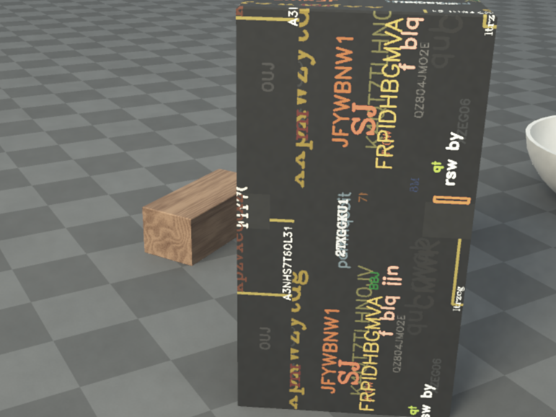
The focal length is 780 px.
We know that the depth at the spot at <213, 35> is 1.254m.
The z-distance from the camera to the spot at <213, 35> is 1.254m.
